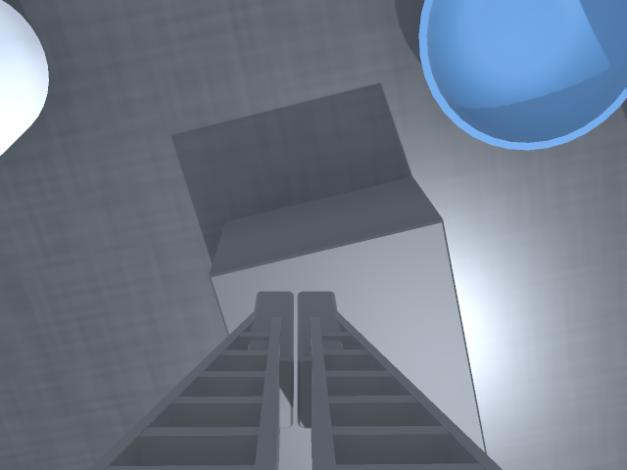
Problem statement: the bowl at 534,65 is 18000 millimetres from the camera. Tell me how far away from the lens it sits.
It looks closer to 274 millimetres, so I'd double-check that 18000 millimetres.

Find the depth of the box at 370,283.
238 millimetres

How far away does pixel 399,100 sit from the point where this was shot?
281 millimetres

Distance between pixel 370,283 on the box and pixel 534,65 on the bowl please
119 millimetres

